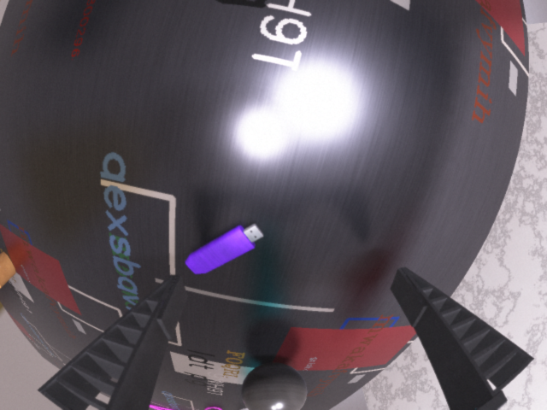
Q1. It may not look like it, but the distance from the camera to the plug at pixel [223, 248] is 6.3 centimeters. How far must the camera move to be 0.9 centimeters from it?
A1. 5.4 centimeters

